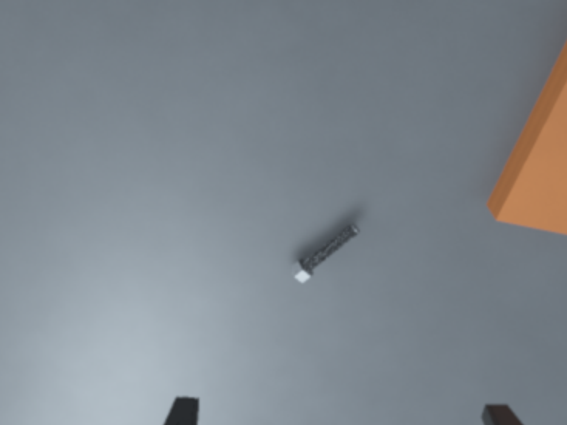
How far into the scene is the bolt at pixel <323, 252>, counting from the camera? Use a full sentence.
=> The bolt at pixel <323, 252> is at a depth of 18.7 cm.
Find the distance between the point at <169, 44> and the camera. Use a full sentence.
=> The camera sees the point at <169, 44> at a depth of 15.5 cm.
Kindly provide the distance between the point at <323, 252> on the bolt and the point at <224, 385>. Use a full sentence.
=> From the point at <323, 252> on the bolt to the point at <224, 385> it is 7.2 cm.
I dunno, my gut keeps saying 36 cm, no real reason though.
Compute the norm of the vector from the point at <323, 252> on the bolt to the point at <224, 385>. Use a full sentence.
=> A straight line from the point at <323, 252> on the bolt to the point at <224, 385> would be 7.2 cm long.
